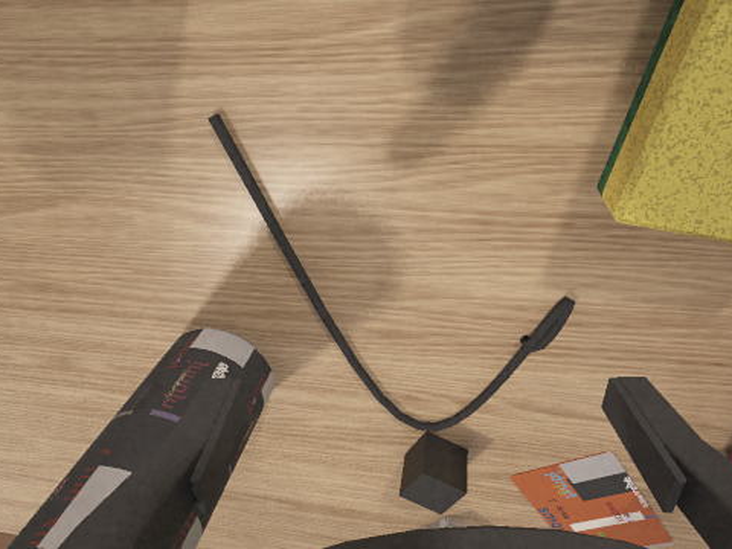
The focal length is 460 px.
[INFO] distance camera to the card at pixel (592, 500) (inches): 9.4
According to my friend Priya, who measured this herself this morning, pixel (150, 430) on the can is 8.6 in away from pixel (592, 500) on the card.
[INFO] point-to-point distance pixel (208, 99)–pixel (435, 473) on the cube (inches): 7.3
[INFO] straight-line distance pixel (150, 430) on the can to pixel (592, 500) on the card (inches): 8.6
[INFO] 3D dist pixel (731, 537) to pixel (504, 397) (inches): 5
